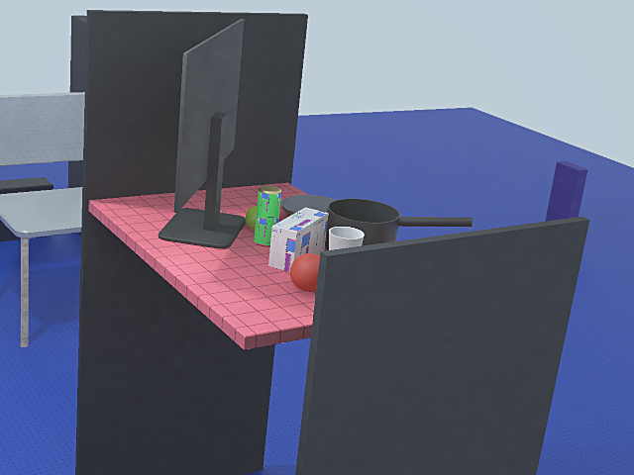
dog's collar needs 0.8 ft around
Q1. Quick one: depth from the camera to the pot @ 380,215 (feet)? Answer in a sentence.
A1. The range from the camera to the pot @ 380,215 is 7.9 ft.

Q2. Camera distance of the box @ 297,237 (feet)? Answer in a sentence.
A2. The distance between the lens and the box @ 297,237 is 7.1 ft.

